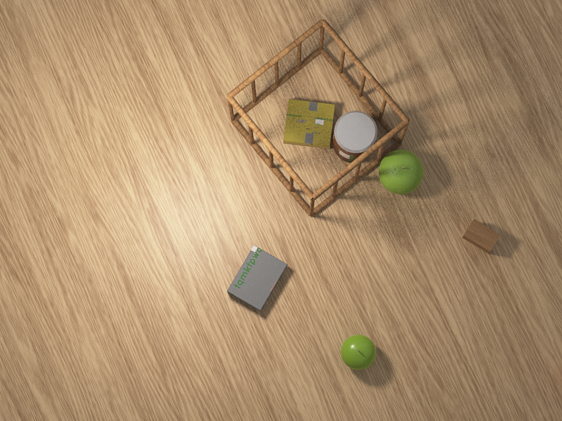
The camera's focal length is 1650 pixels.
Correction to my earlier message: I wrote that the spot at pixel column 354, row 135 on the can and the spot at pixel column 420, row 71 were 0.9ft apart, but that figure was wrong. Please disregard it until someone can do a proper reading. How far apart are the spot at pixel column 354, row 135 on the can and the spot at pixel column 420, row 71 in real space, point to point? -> 0.7ft.
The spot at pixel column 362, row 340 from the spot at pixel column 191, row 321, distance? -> 1ft.
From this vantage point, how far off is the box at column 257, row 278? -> 9.4ft.
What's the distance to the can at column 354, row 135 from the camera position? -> 9.2ft.
